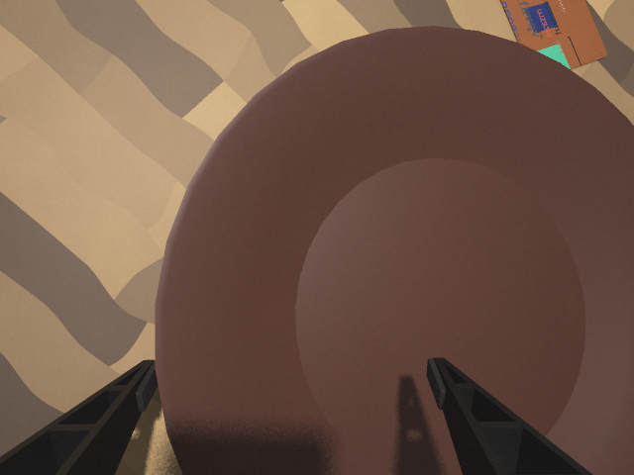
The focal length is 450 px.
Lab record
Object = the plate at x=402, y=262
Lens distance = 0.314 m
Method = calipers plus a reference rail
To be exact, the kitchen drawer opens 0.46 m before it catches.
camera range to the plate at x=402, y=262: 0.314 m.
